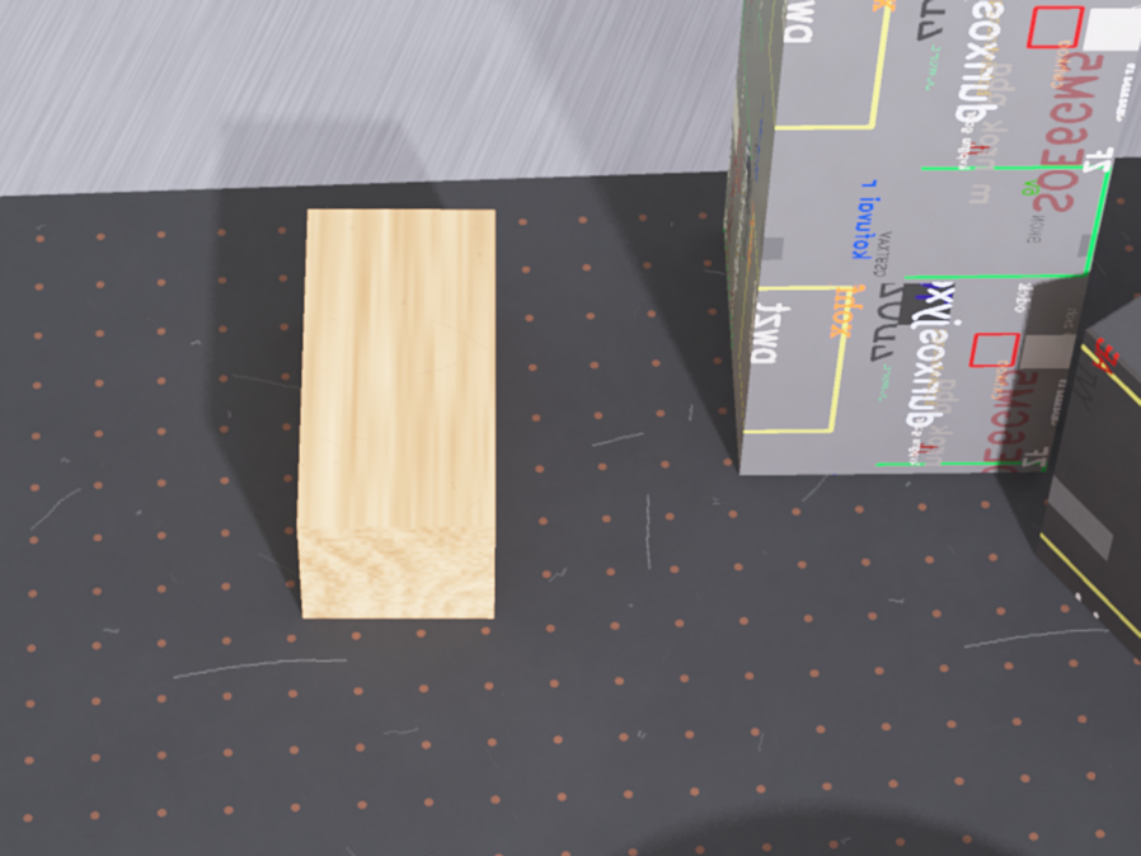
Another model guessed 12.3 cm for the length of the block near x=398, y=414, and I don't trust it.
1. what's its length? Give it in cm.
9.4
